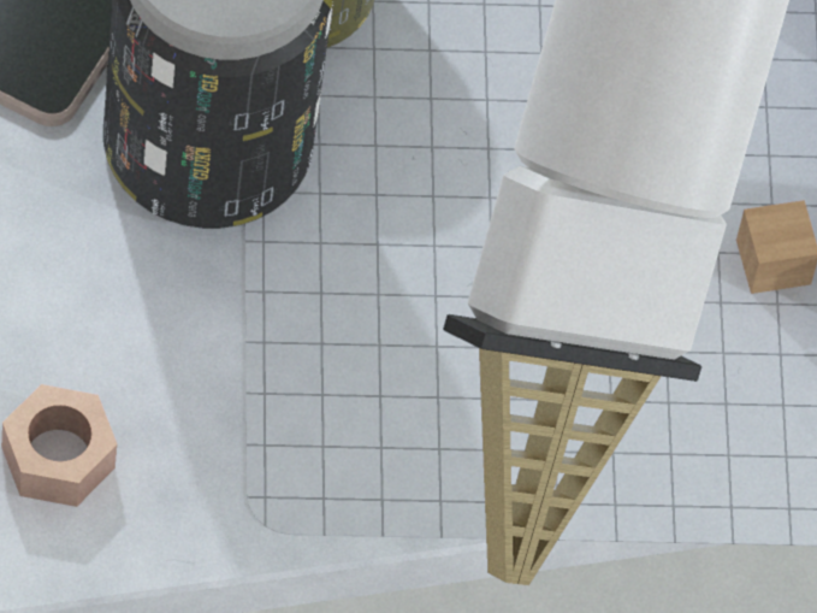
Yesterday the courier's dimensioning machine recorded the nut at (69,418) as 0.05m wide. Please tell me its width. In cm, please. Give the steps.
Actual size = 5.0 cm, as given
Answer: 5.0 cm
